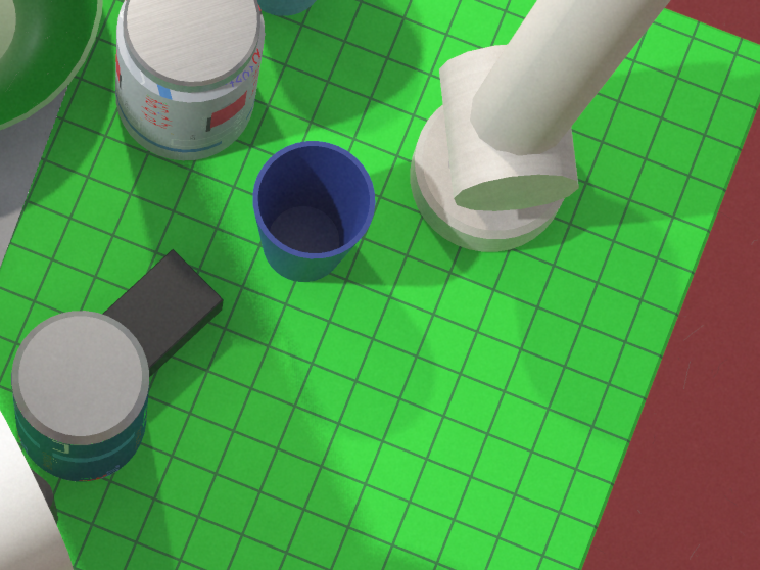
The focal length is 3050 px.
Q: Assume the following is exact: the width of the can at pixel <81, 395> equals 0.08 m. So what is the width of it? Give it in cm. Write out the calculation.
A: Real size ≈ 8.0 cm (as stated)
So the width is 8.0 cm.
